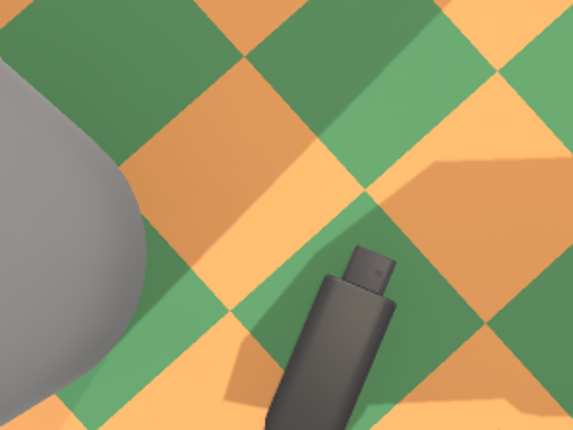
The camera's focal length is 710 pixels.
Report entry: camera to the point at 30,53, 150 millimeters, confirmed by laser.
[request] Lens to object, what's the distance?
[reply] 150 millimeters
